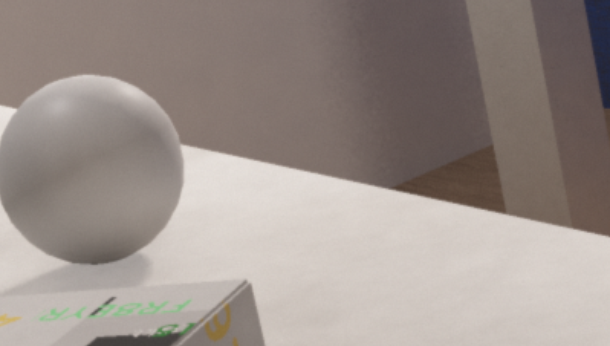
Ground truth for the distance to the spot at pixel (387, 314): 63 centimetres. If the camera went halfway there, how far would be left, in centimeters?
31.5
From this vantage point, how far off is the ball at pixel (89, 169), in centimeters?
71.2
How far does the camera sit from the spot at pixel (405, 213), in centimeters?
73.1
